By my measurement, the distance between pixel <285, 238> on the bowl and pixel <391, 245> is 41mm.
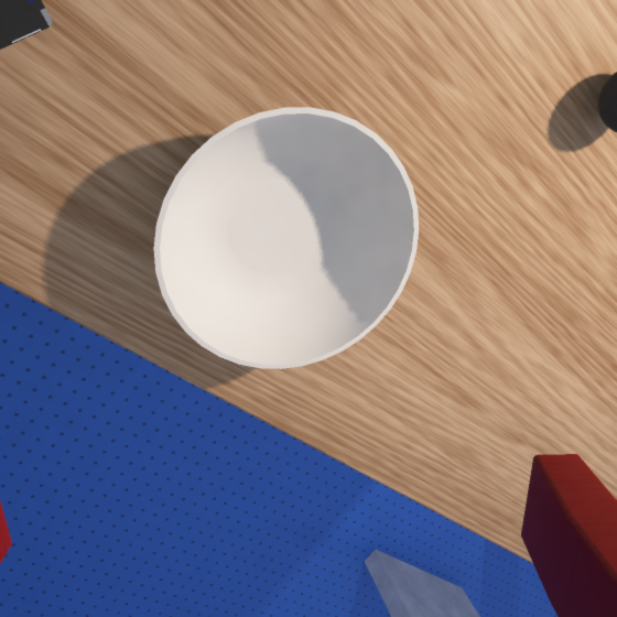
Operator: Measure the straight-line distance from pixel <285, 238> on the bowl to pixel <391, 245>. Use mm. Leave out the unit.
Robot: 41
